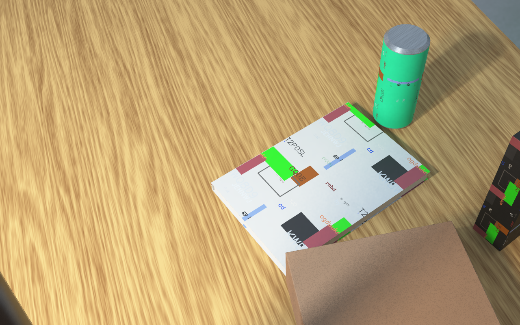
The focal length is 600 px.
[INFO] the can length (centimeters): 13.7
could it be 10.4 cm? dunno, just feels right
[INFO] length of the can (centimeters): 13.7
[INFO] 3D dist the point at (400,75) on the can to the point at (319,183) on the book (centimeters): 15.9
